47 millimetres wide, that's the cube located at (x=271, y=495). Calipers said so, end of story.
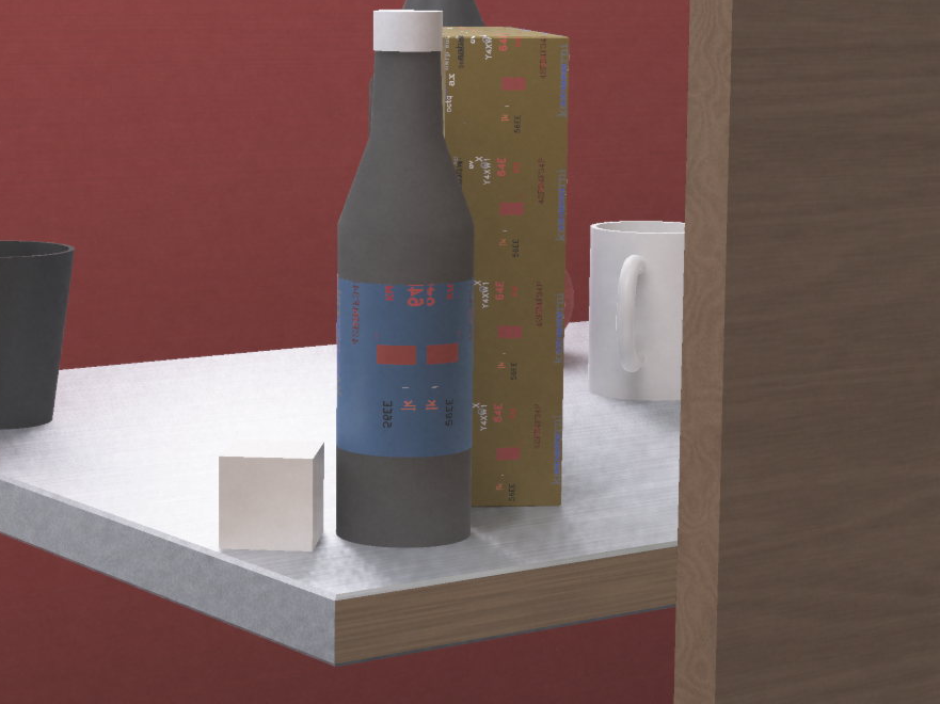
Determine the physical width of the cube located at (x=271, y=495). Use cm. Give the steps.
Physical size ≈ 4.7 cm (your figure)
No estimate is needed, so the answer is 4.7 cm.
